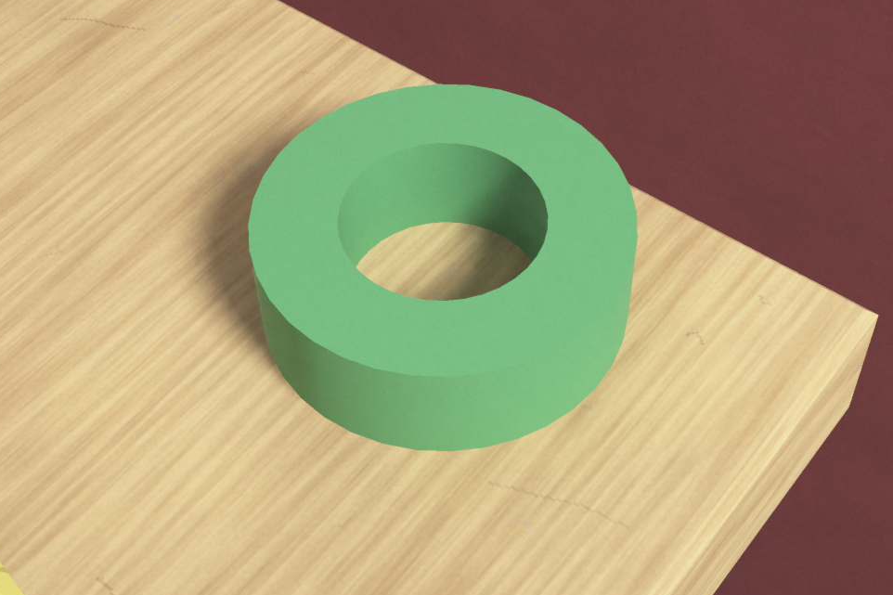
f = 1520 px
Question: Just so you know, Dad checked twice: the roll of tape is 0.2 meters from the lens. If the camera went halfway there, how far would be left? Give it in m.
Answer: 0.1 meters

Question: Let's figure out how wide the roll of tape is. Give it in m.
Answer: 0.052 meters

